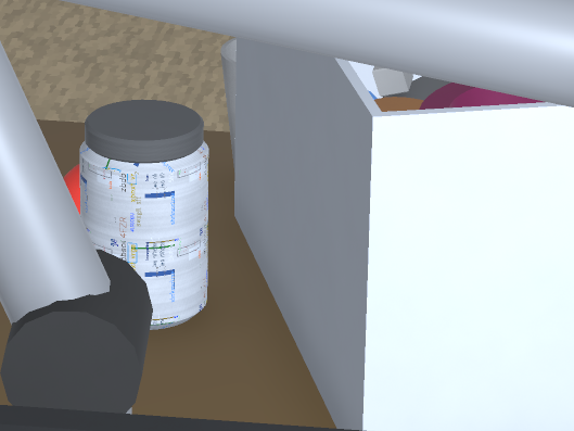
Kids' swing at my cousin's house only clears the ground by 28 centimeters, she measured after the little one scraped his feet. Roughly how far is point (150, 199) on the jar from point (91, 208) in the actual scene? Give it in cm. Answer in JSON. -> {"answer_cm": 4}
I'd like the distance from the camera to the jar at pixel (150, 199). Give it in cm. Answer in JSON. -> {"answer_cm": 169}
